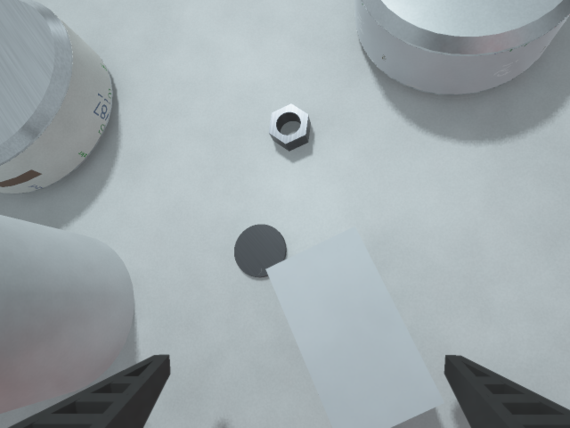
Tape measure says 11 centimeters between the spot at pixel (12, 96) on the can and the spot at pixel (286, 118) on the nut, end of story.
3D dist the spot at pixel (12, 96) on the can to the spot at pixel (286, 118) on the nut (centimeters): 11
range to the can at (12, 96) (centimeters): 16
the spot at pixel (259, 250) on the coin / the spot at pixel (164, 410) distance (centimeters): 7
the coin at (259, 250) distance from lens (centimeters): 16
